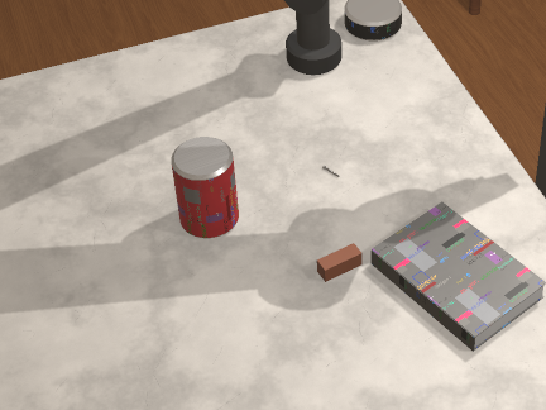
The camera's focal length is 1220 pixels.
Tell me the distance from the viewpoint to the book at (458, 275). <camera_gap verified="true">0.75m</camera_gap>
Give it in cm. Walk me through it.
Distance ≈ 75.0 cm (your figure)
No estimate is needed, so the answer is 75.0 cm.
